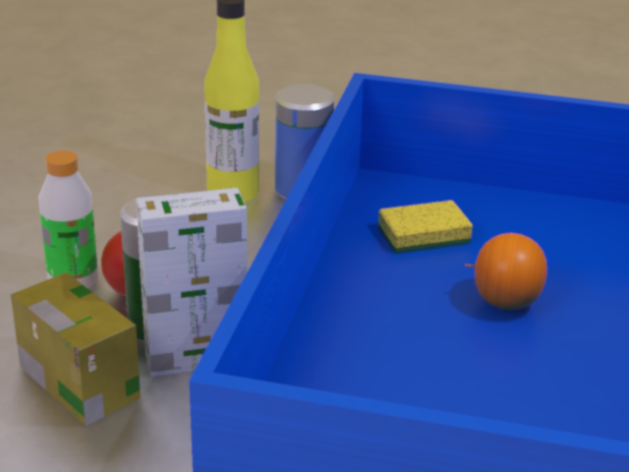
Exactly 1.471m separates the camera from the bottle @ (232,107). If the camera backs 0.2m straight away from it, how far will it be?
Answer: 1.671m.
